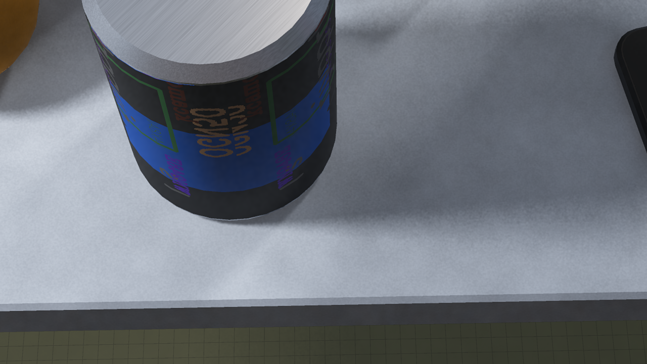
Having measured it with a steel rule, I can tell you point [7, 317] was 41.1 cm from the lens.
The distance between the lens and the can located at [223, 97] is 33.6 cm.
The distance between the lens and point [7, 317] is 41.1 cm.
